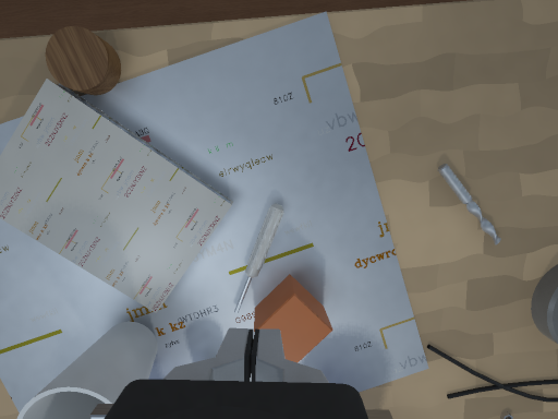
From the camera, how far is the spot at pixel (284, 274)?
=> About 0.328 m
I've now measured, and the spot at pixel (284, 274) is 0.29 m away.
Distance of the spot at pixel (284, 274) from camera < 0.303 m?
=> Yes
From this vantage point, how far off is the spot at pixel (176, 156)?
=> About 0.269 m
